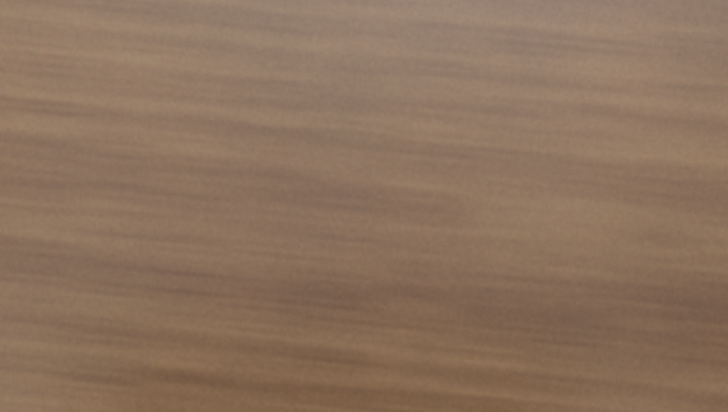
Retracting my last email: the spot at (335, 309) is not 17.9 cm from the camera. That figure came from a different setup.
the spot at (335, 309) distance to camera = 17.4 cm
